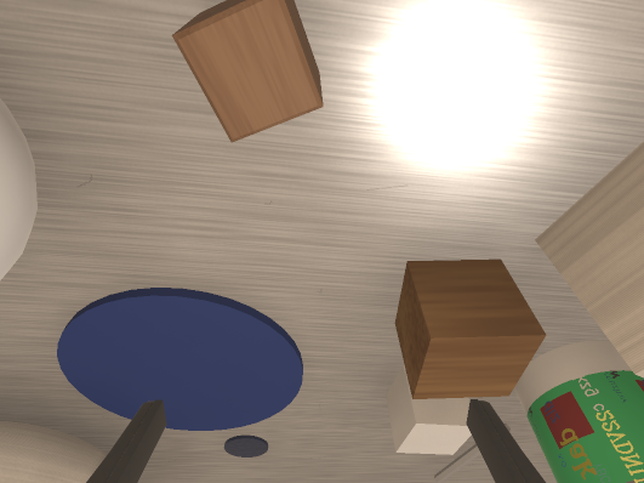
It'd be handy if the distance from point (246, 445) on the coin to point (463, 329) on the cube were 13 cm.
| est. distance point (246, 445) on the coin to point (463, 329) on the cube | 15.9 cm. |
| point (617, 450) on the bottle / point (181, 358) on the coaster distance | 16.5 cm. |
